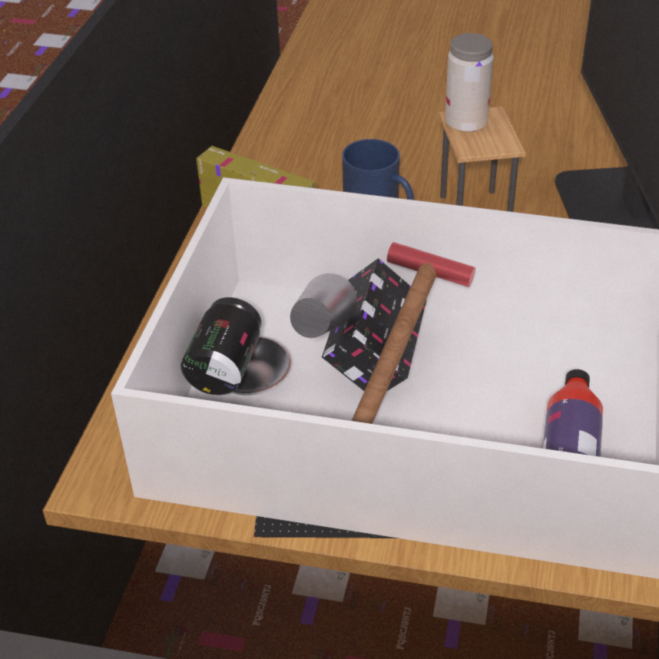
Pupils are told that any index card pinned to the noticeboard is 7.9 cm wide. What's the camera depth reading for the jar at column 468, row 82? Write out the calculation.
True size: about 6.1 cm
Edge pixels: (447, 81), (491, 83)
Apparent size = sqrt((491 - 447)^2 + (83 - 81)^2) = 44 px
Focal length: about 1110 px
Distance from the camera = focal length * true size / apparent size = 1110 * 6.1 / 44 = 153.9 cm
